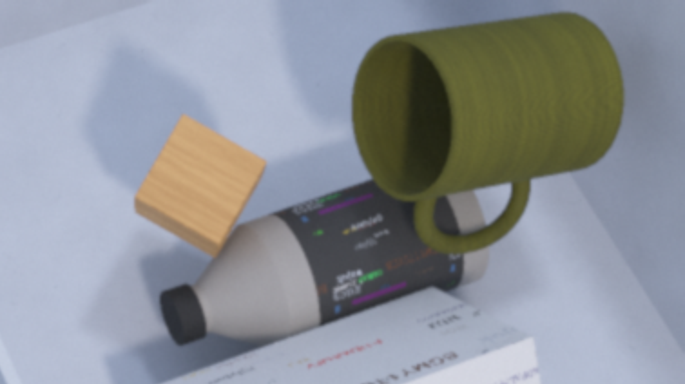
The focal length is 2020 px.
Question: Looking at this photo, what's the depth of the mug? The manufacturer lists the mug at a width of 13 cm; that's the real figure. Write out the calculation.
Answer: Actual size = 13.0 cm (given)
Edges: (359, 153), (620, 117)
Apparent size = √((620 - 359)² + (153 - 117)²) = 263 px
Distance = focal length · actual size / apparent size = 2020 · 13.0 / 263 = 99.8 cm
